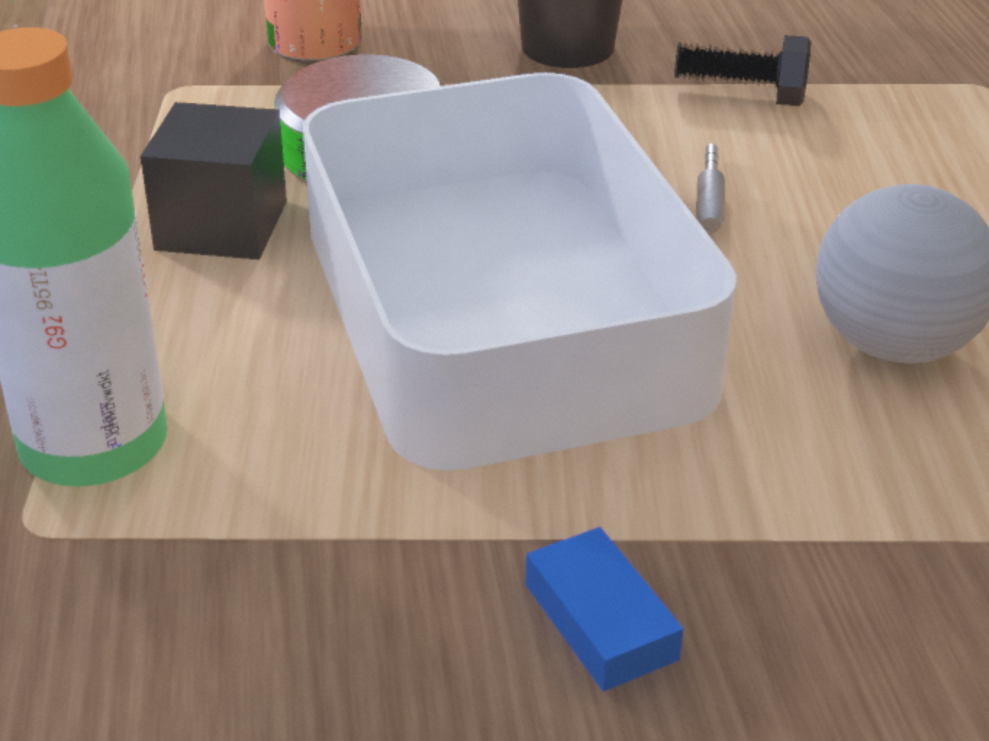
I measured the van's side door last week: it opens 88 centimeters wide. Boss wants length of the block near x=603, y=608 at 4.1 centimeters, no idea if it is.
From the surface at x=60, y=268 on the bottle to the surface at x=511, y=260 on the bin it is 23 centimeters.
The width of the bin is 15.1 centimeters.
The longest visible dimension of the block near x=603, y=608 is 5.3 centimeters.
